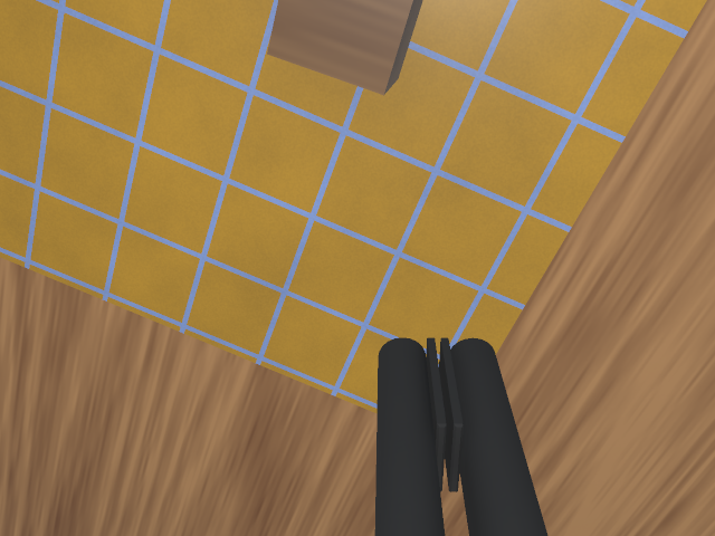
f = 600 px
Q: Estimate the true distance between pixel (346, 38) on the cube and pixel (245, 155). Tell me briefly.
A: Estimated: 2.5 inches.
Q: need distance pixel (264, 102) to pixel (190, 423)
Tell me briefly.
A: They're about 5.4 inches apart.
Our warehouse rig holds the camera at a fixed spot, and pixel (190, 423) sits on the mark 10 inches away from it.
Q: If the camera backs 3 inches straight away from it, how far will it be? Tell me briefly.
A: Going by the figure you gave, it's 13 inches.
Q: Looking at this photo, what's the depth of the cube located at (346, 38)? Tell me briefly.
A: It's 5.8 inches away.
